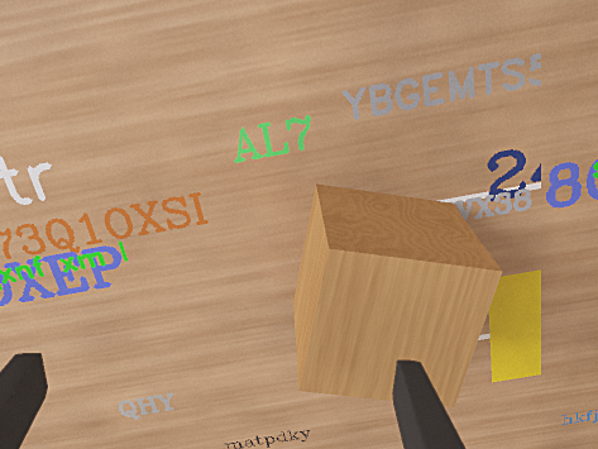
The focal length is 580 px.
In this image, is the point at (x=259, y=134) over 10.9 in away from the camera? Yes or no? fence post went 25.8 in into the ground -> No
